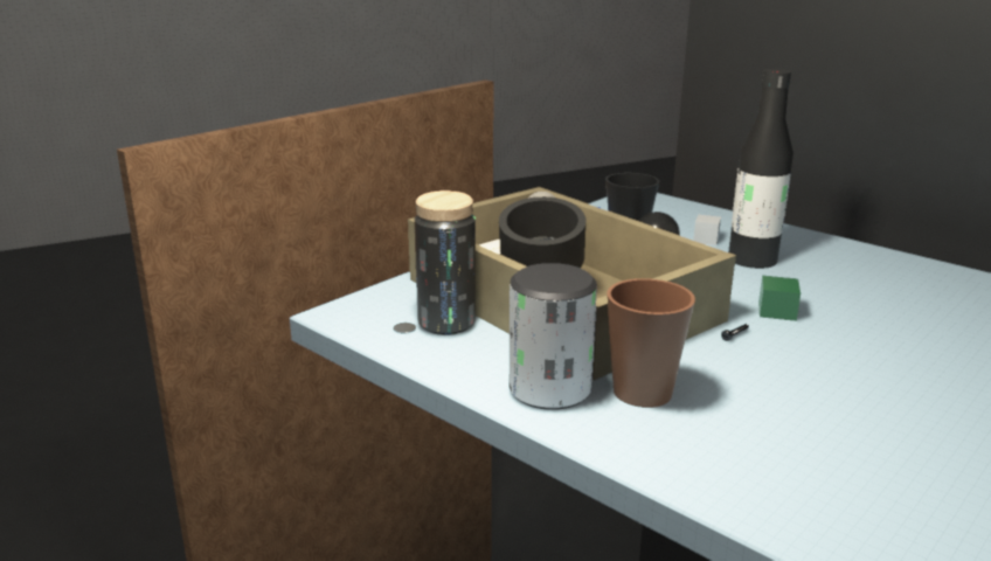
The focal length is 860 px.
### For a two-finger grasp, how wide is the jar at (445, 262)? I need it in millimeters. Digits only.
57

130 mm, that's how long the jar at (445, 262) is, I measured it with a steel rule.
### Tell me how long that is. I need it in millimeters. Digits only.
130

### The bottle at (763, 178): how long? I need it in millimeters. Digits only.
213

